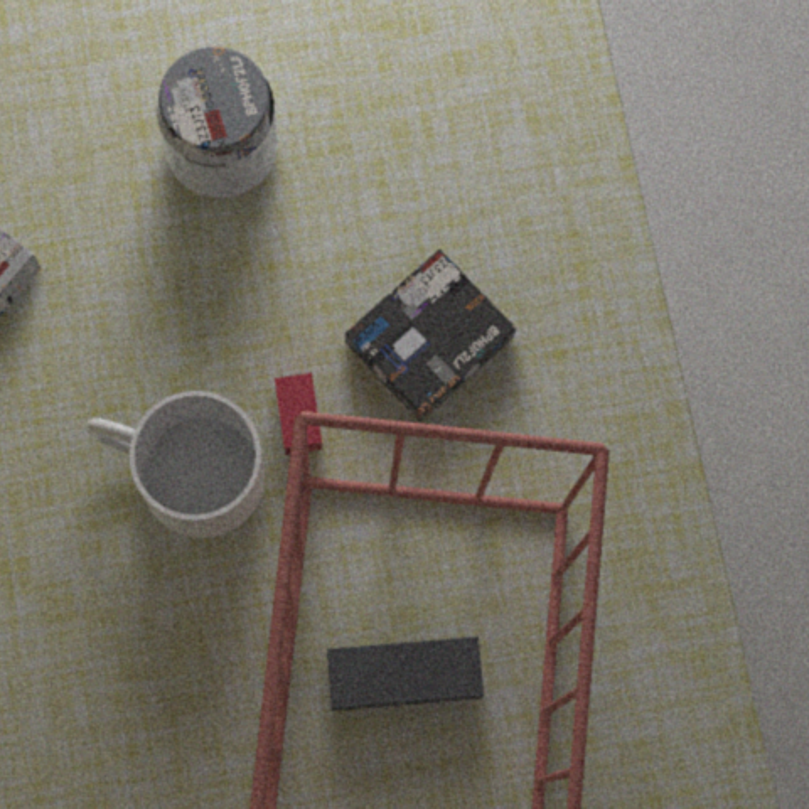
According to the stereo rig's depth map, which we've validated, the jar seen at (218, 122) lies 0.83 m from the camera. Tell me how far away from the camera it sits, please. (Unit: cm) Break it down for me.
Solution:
Distance = 83.0 cm (as stated)
There's nothing to calculate: the depth is 83.0 cm.
